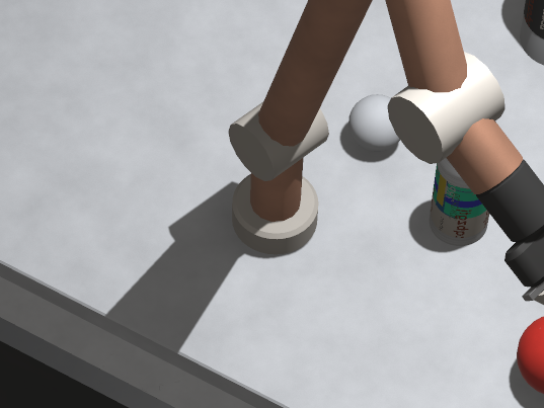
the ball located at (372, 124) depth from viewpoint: 2.51 m.
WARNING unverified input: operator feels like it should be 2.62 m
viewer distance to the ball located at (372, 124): 2.51 m.
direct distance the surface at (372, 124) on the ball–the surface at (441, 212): 0.12 m.
